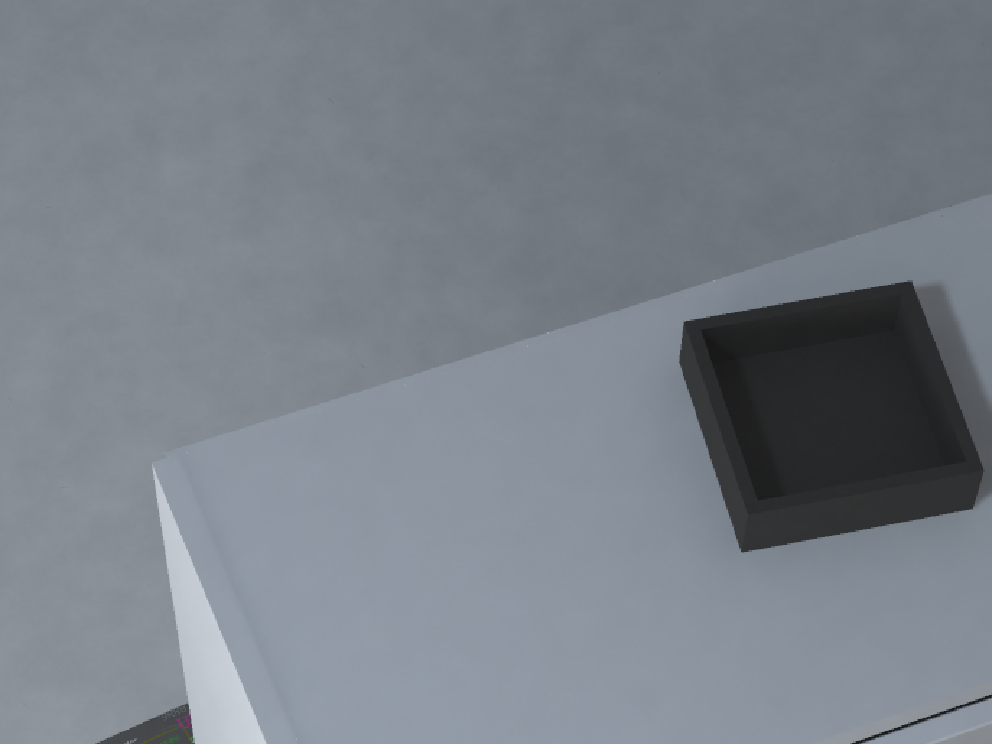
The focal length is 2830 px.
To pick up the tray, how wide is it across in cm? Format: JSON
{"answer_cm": 11}
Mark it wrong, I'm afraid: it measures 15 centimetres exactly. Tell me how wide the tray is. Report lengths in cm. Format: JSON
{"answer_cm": 15}
